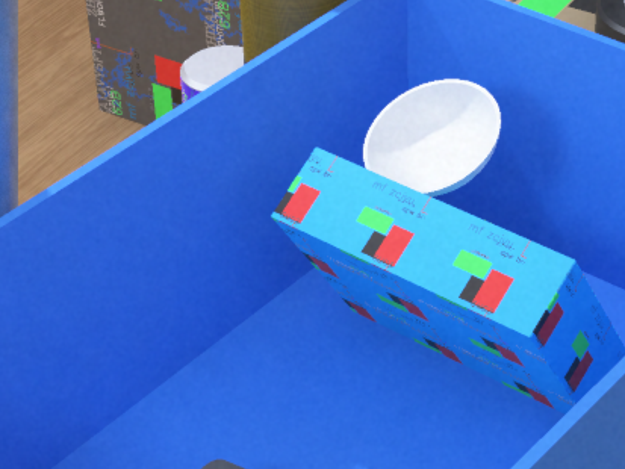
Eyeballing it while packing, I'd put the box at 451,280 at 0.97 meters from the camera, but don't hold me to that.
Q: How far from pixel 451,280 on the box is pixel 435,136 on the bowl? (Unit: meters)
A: Approximately 0.17 meters.
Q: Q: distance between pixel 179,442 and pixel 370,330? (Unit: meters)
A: Just about 0.18 meters.
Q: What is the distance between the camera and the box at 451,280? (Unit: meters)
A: 1.22 meters, roughly.
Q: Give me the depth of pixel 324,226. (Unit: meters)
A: Approximately 1.27 meters.
